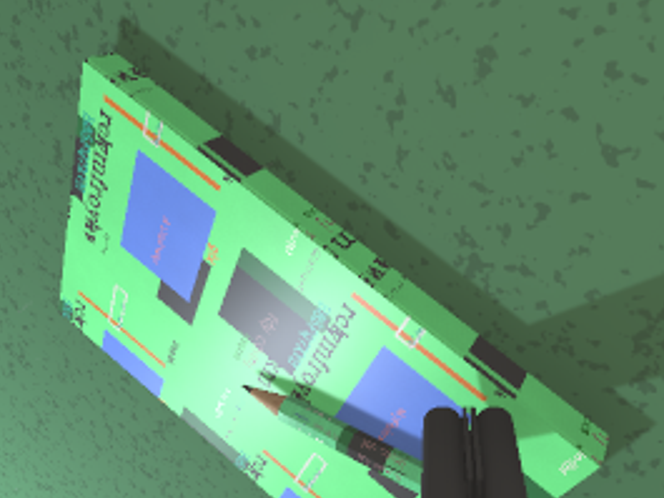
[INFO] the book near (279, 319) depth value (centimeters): 20.1
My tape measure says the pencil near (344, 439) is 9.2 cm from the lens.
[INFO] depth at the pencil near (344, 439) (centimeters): 9.2
